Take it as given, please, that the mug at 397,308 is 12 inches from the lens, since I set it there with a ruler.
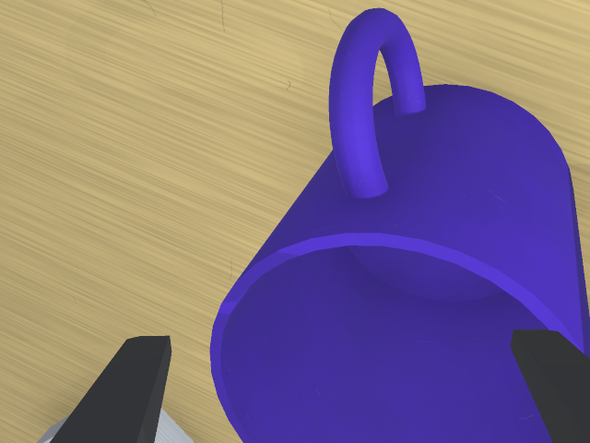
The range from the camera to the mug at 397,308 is 12 inches.
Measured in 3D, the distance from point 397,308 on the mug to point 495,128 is 4 inches.
